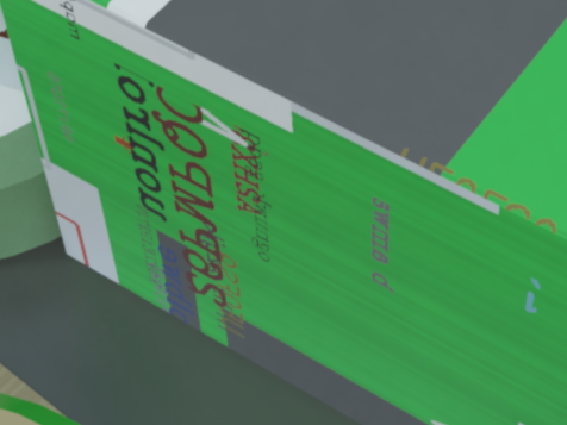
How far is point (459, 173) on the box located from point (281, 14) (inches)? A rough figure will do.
Approximately 2 inches.

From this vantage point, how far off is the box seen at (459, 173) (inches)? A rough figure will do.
Approximately 9 inches.

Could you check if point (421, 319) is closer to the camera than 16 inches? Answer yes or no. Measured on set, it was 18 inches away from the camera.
No.

